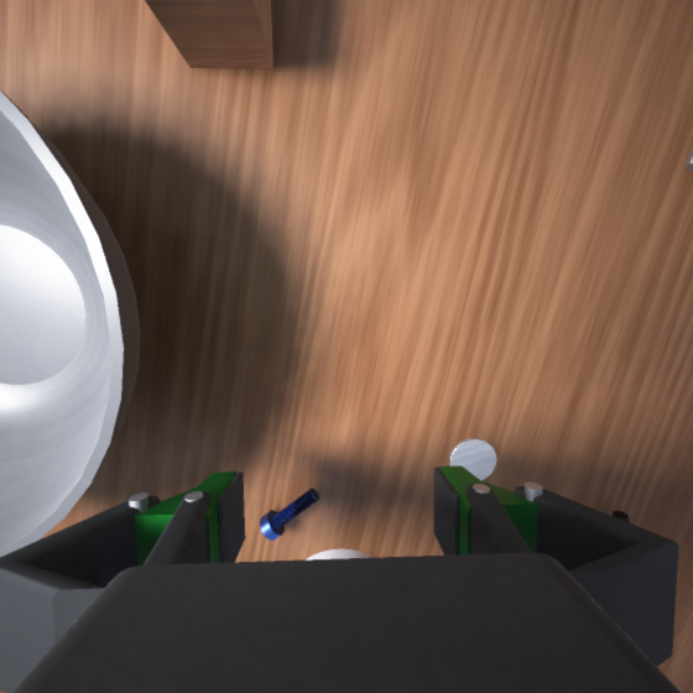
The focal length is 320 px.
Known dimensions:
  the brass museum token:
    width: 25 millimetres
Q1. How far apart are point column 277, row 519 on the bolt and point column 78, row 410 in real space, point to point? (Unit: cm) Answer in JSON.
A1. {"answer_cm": 9.2}

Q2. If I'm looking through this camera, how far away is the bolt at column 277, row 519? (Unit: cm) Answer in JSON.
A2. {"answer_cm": 14.1}

